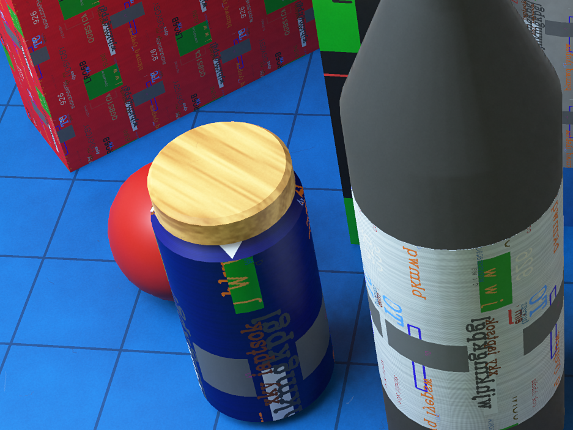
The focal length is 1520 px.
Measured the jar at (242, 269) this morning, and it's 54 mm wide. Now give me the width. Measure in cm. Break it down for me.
Real span ≈ 5.4 cm, as given
There's nothing to calculate: the width is 5.4 cm.
